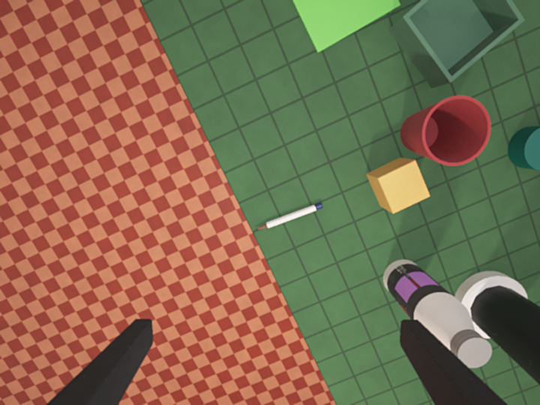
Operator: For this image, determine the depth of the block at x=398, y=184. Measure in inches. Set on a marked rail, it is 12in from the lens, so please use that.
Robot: 12
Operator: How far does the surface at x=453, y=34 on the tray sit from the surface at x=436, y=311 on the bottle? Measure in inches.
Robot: 10
